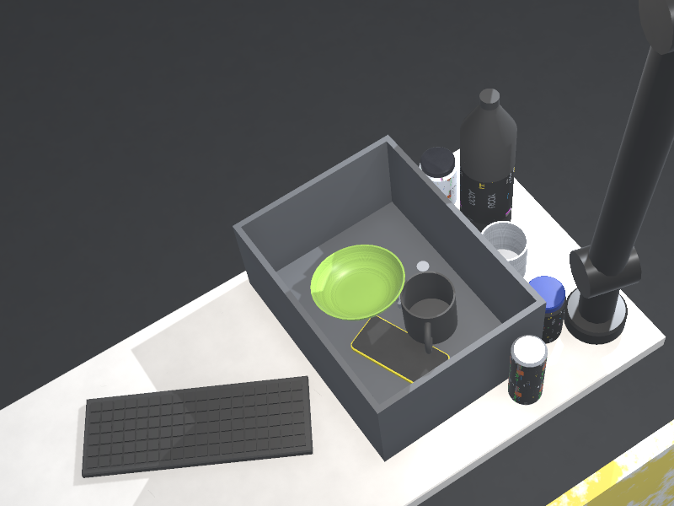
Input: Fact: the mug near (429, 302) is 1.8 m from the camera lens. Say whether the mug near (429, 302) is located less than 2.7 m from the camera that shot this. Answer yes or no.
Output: yes
